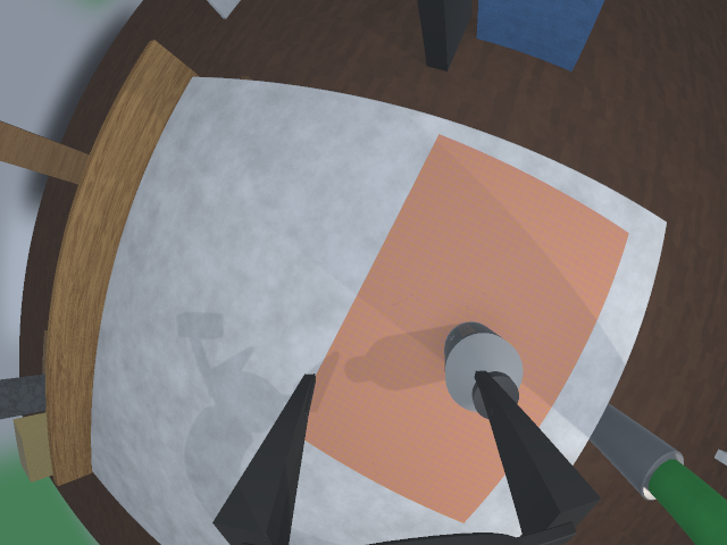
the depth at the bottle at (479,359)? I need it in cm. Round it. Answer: Estimated at 22 cm.
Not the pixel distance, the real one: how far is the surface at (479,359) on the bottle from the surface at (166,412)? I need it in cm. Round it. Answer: Straight line: 57 cm.
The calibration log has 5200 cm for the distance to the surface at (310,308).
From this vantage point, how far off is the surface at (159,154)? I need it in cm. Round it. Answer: 54 cm, roughly.
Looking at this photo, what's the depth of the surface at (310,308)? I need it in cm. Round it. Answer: Roughly 43 cm. The 5200 cm figure must have the wrong number or unit.
